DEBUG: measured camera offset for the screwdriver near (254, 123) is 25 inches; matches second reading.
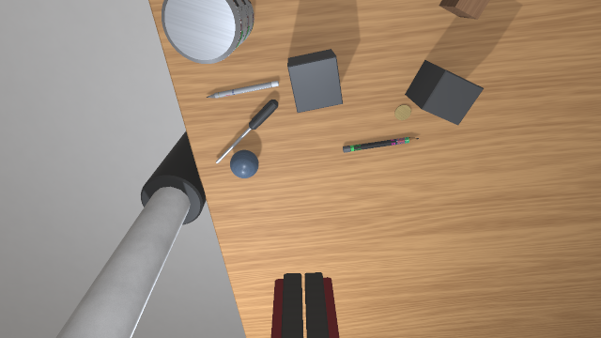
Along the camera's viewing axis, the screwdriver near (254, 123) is 25 inches out.
